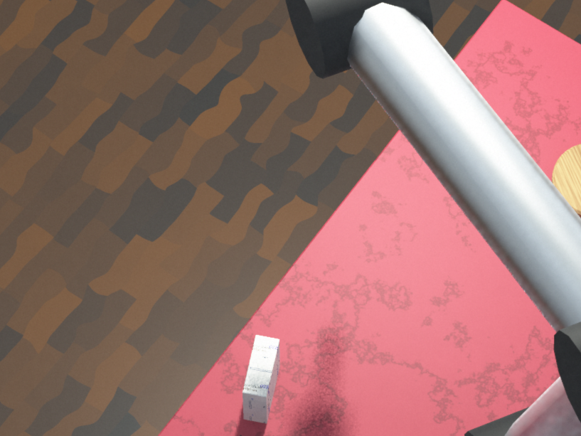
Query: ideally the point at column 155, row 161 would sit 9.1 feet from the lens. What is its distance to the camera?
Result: ~11.8 feet.
